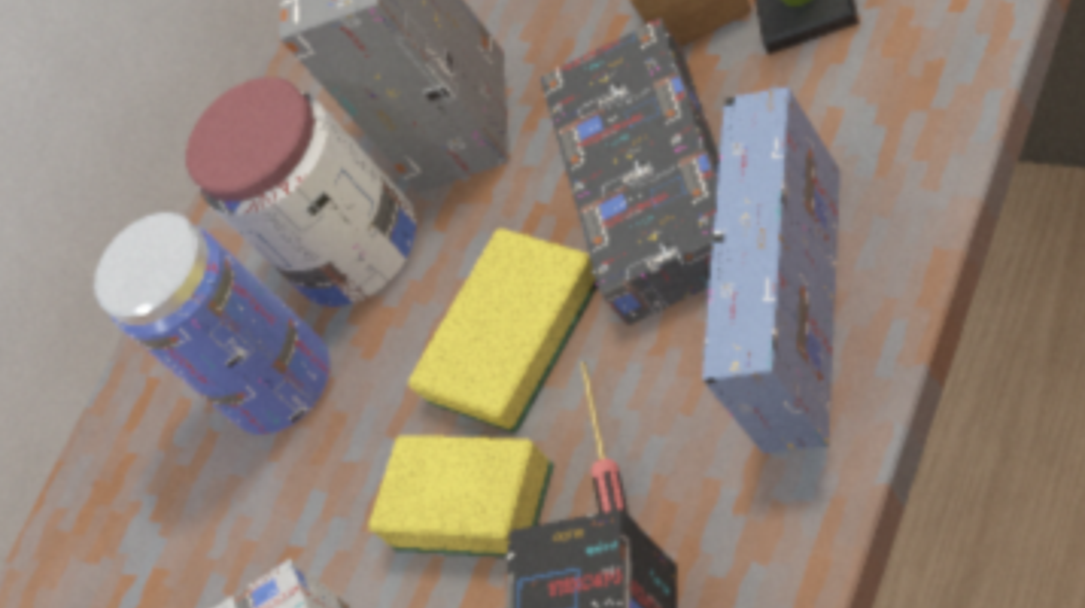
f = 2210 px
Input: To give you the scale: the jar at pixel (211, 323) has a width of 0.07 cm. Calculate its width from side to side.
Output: I think there's been a mix-up: it looks like 0.07 m, not 0.07 cm.
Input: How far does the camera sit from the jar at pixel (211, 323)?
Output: 1.24 m
